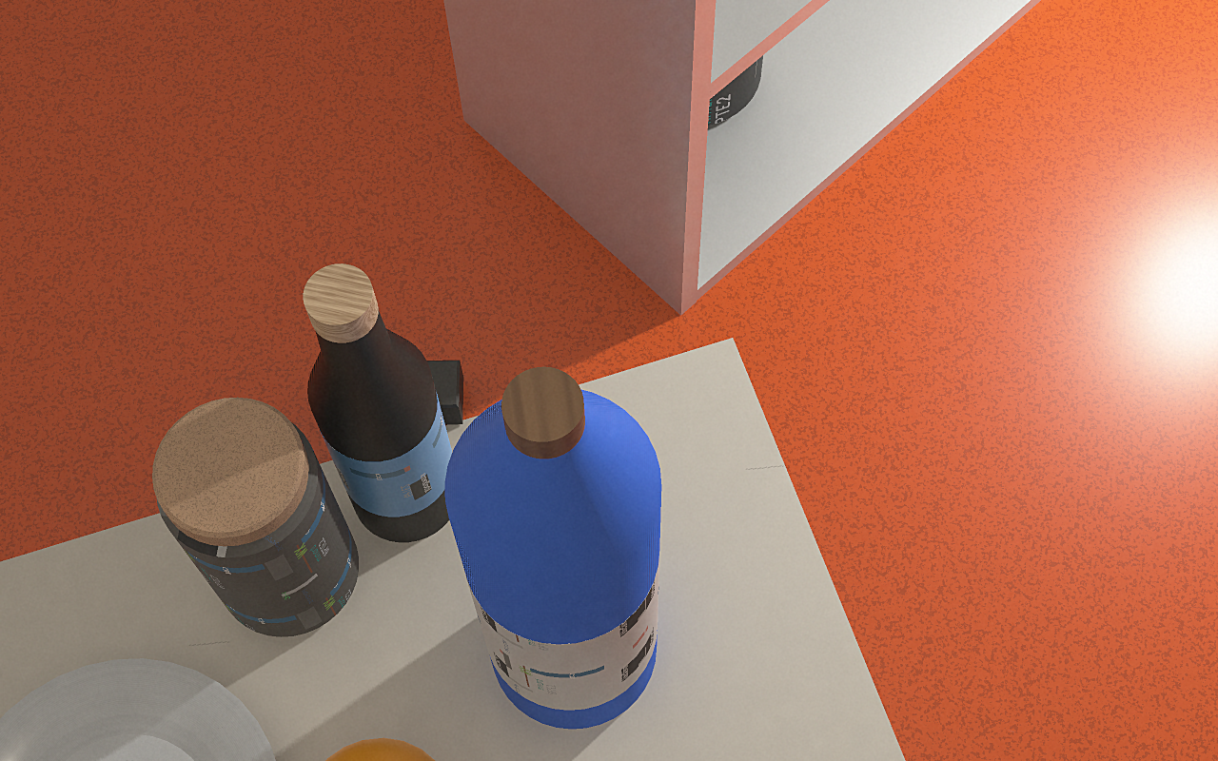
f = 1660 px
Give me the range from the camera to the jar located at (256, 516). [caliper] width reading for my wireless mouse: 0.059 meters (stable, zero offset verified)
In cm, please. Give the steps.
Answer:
True size: about 7.2 cm
Opposite edges: (187, 552), (327, 482)
Size in pixels = sqrt((327 - 187)^2 + (552 - 482)^2) = 157 px
Depth = focal length * true size / size in pixels = 1660 * 7.2 / 157 = 76.1 cm
